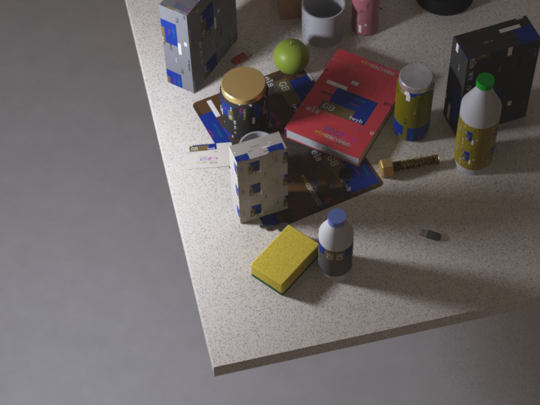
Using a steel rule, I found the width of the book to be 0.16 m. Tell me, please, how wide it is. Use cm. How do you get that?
Physical size = 16.0 cm (as stated)
So the width is 16.0 cm.
